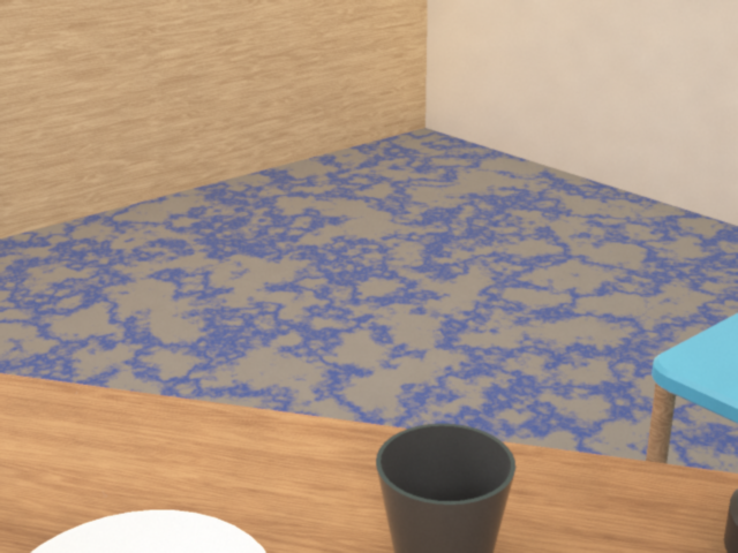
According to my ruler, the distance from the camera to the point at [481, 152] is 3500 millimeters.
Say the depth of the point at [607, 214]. 2968 millimeters.
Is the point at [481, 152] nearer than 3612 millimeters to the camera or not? Yes.
